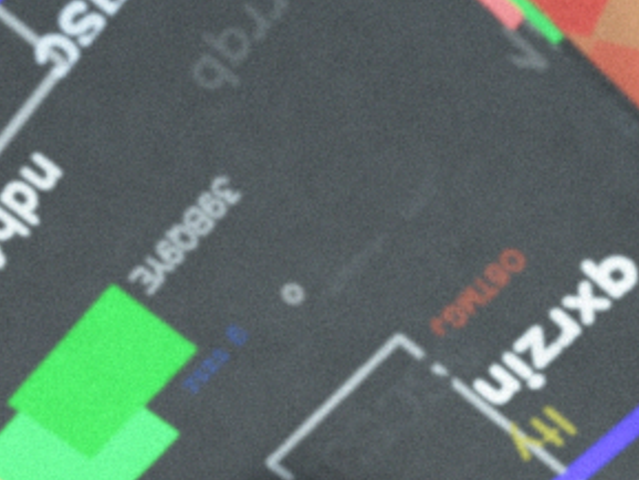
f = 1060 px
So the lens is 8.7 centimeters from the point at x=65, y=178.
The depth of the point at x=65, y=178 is 8.7 centimeters.
